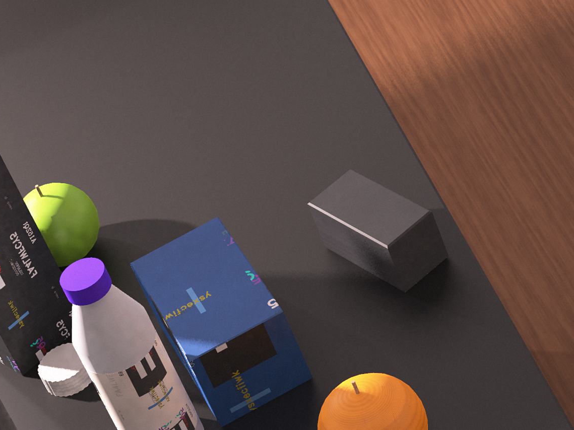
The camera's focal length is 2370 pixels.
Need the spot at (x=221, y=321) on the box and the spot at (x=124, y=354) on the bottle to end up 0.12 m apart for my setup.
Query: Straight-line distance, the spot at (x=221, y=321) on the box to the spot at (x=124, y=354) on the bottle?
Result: 0.09 m.
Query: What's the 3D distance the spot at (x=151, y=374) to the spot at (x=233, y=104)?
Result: 0.39 m.
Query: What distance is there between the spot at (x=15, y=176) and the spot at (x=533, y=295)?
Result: 0.89 m.
